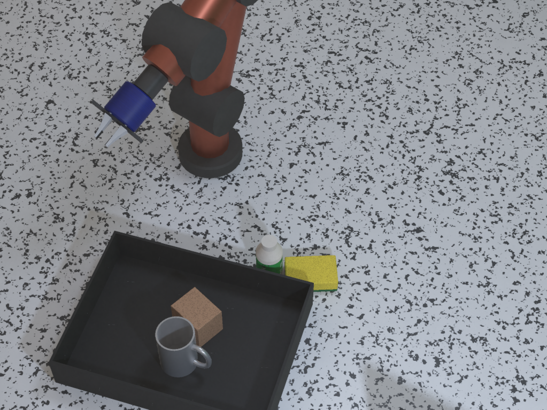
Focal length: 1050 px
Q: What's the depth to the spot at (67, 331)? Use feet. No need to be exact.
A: The depth at the spot at (67, 331) is 6 feet.
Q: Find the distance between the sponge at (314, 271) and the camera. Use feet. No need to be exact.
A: Measured from the camera, the sponge at (314, 271) is 7 feet away.
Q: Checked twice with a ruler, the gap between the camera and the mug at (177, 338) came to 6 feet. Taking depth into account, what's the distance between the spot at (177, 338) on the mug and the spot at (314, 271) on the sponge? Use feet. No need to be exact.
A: A string stretched from the spot at (177, 338) on the mug to the spot at (314, 271) on the sponge would measure 1 foot.
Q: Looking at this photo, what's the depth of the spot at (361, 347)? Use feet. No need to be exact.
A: The depth at the spot at (361, 347) is 6 feet.
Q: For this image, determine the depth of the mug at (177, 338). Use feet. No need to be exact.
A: The distance from the camera to the mug at (177, 338) is 6 feet.
